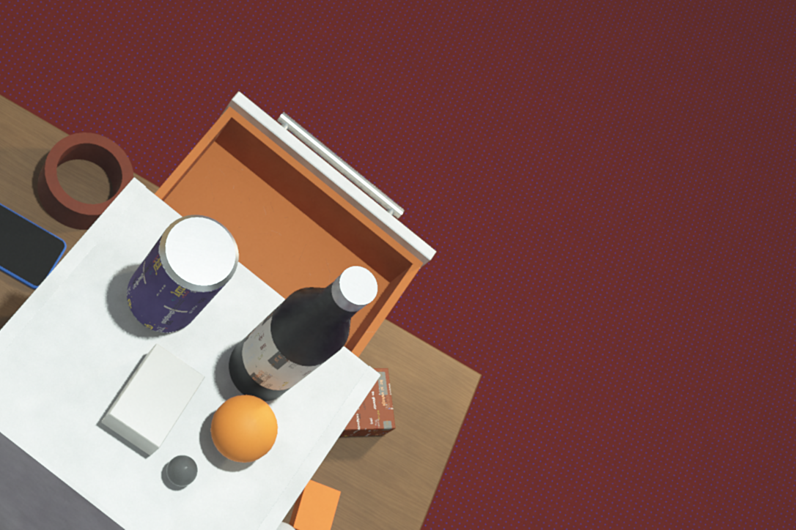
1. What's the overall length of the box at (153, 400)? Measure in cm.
8 centimeters.
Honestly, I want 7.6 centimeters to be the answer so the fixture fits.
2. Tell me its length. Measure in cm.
8 centimeters.
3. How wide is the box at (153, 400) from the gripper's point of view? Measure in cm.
5.1 centimeters.
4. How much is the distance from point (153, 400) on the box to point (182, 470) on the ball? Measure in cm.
6.3 centimeters.
